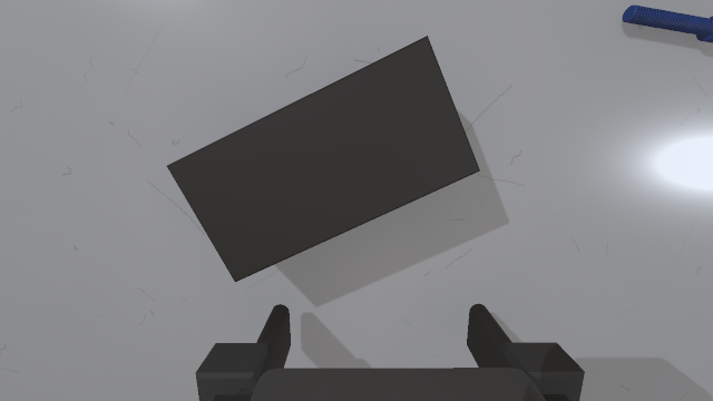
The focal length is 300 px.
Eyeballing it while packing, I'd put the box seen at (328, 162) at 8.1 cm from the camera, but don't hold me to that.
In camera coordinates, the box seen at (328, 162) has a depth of 10.1 cm.
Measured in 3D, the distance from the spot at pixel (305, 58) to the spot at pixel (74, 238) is 13.5 cm.
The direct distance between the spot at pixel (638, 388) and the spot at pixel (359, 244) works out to 16.5 cm.
